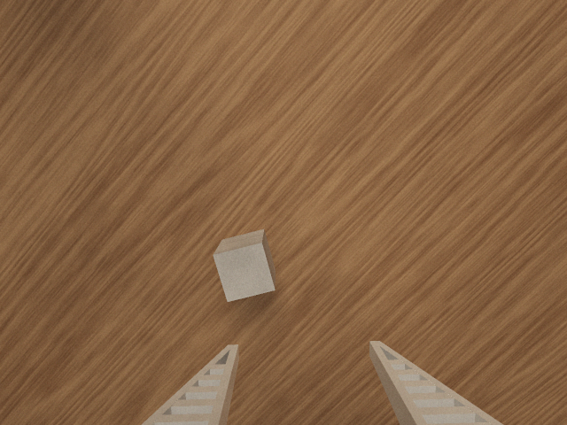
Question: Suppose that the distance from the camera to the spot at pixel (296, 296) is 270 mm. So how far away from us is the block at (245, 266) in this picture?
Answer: It's 224 mm away.

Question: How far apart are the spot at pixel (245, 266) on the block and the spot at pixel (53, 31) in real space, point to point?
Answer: I get 209 mm.

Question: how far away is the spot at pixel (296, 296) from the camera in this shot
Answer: The depth is 270 mm.

